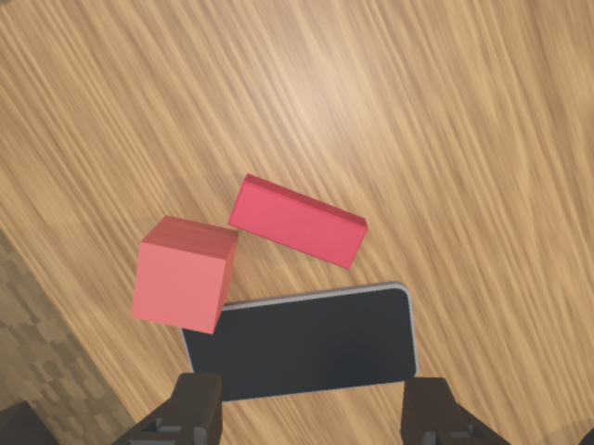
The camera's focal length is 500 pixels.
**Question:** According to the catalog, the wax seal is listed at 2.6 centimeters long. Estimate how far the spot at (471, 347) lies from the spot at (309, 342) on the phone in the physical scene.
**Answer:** Around 11 centimeters.

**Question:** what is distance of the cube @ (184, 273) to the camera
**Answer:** 27.7 centimeters from the camera.

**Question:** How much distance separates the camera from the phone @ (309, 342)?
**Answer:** About 33.2 centimeters.

